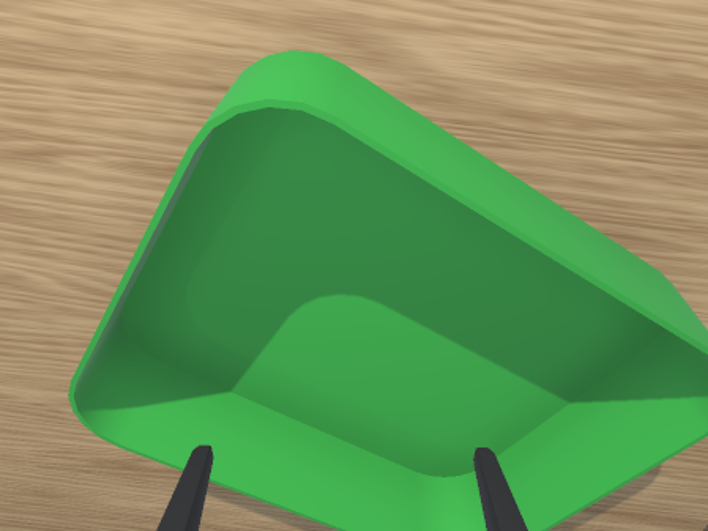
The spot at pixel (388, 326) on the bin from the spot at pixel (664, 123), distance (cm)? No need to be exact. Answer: 17 centimeters
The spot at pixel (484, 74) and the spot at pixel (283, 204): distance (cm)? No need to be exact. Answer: 11 centimeters
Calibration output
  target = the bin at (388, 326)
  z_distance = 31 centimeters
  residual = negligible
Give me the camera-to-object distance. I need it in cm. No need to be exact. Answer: 31 centimeters
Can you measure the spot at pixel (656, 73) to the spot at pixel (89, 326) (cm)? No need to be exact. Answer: 33 centimeters
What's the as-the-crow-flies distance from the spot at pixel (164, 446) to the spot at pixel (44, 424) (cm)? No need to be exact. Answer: 14 centimeters
